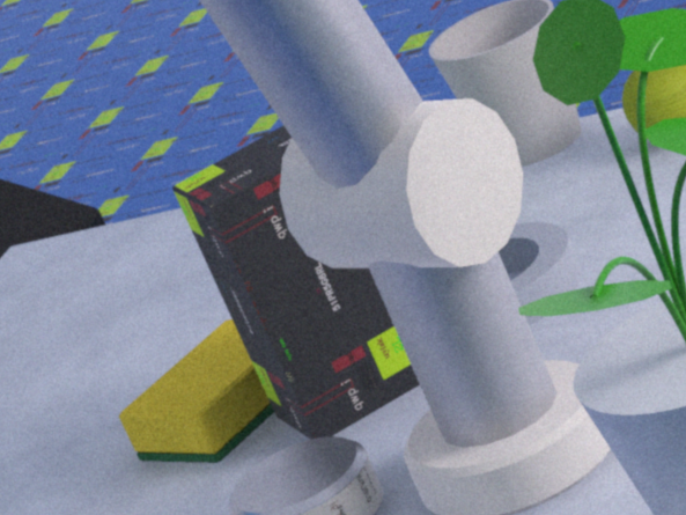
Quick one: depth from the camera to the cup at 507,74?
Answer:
approximately 7.1 feet
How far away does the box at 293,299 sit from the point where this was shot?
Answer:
approximately 6.3 feet
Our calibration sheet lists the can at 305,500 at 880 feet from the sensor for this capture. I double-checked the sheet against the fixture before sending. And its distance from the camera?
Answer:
880 feet can't be right. It looks like about 5.9 feet.
